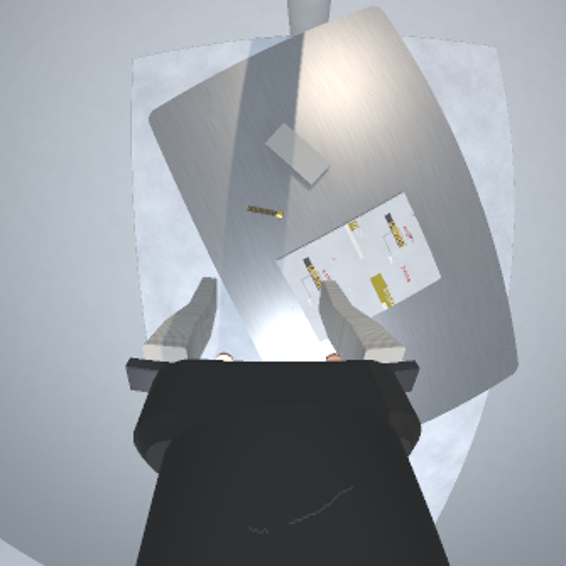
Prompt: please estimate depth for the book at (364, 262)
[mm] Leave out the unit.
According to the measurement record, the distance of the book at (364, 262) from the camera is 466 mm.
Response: 466

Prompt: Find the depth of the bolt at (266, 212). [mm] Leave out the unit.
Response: 458

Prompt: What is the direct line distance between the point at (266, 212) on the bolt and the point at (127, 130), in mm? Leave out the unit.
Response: 1130

